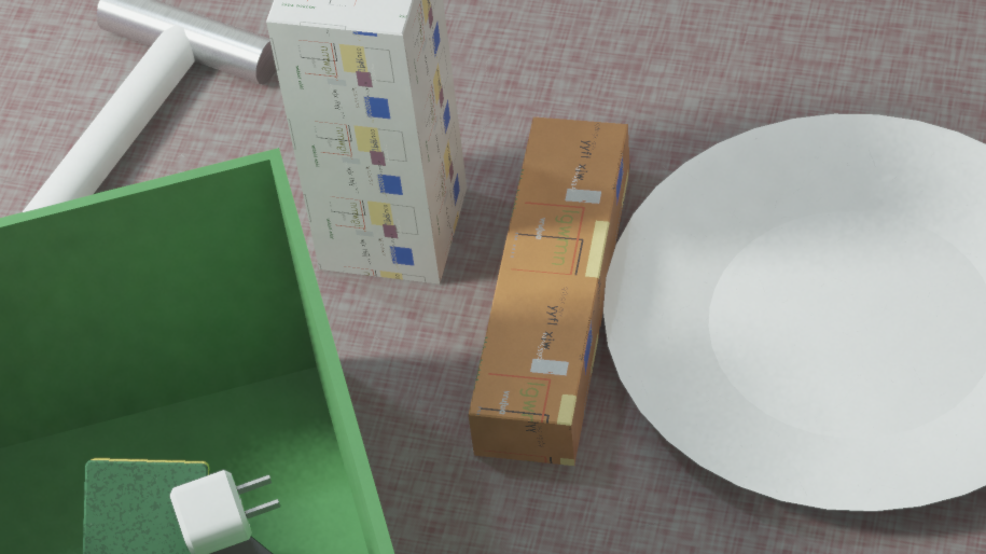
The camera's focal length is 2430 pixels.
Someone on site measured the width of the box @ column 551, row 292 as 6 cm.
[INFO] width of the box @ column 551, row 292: 6 cm
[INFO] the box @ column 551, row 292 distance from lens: 135 cm
